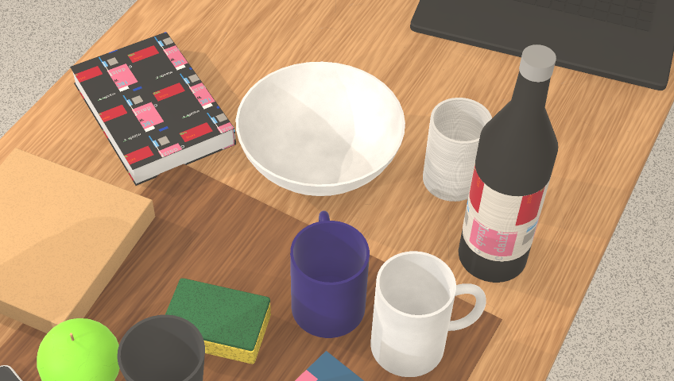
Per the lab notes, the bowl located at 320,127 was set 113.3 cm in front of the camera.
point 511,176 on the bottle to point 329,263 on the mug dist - 20.1 cm.
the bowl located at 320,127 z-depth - 113.3 cm.
